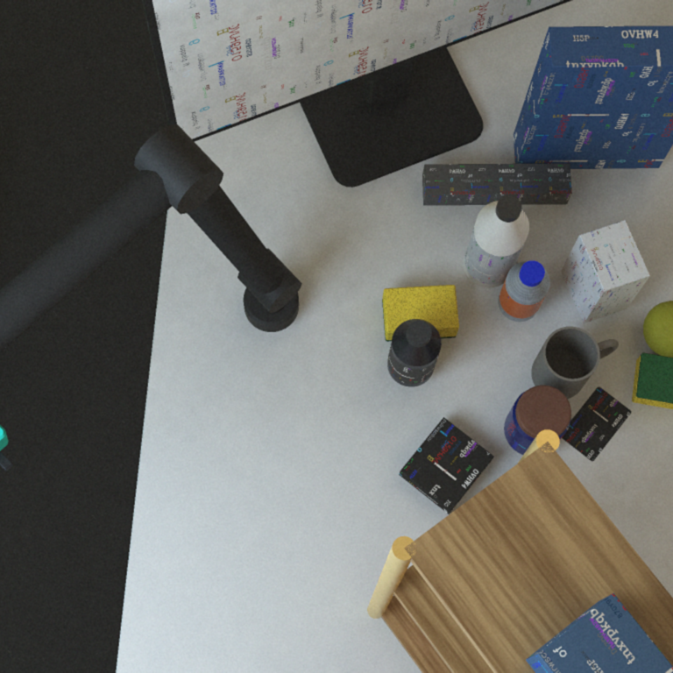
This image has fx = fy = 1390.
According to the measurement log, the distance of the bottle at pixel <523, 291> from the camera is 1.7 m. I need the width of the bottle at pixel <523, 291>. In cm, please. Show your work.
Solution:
Depth: about 170.0 cm (given)
Opposite edges: (505, 281), (542, 300)
Apparent span = sqrt((542 - 505)^2 + (300 - 281)^2) = 42 px
Real span = depth * apparent span / focal length = 170.0 * 42 / 1390 = 5.1 cm
